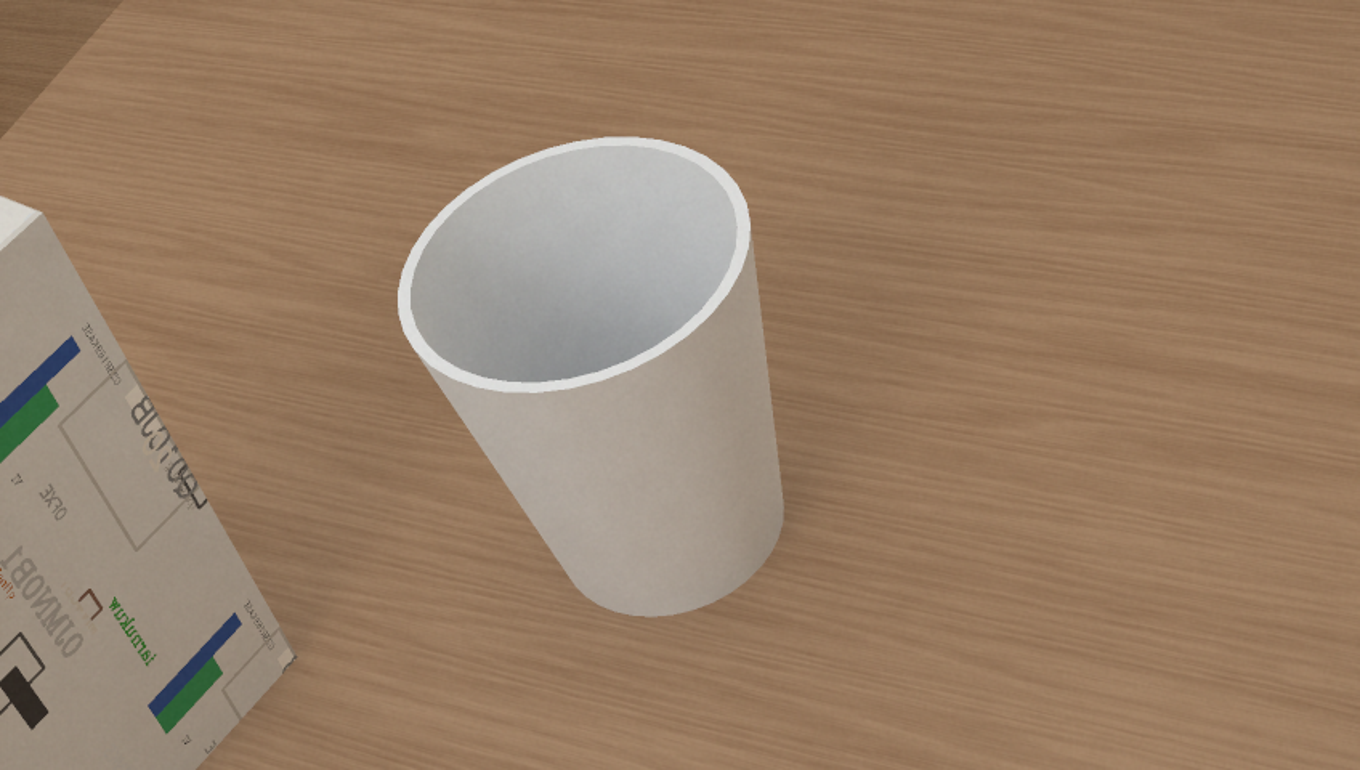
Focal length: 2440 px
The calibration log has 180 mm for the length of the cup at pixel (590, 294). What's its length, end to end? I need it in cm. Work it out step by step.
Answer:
True size = 18.0 cm (as stated)
Answer: 18.0 cm
